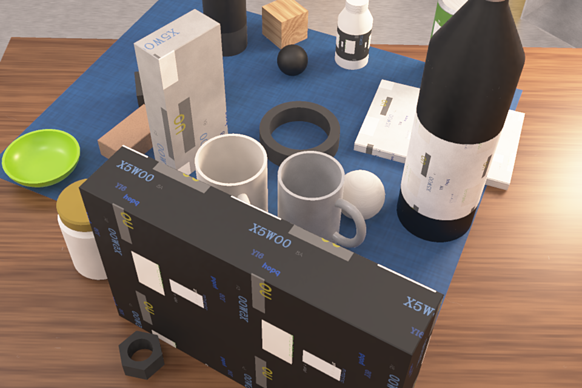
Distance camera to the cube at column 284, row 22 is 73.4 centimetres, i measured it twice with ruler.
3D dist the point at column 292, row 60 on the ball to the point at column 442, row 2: 15.4 centimetres
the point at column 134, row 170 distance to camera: 43.8 centimetres
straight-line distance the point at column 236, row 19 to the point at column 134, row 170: 32.5 centimetres
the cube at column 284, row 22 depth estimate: 73.4 centimetres
